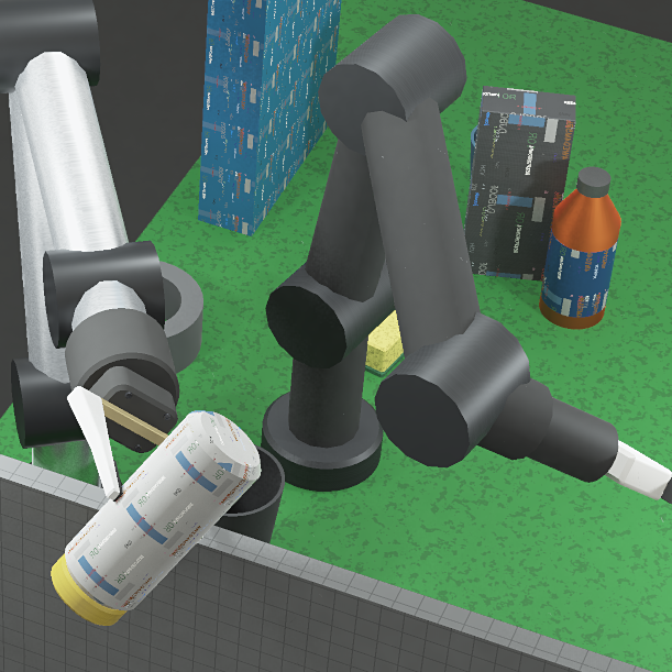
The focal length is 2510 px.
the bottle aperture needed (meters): 0.06
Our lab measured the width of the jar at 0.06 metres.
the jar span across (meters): 0.06
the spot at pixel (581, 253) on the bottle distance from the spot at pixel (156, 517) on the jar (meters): 0.78
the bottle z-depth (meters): 2.33
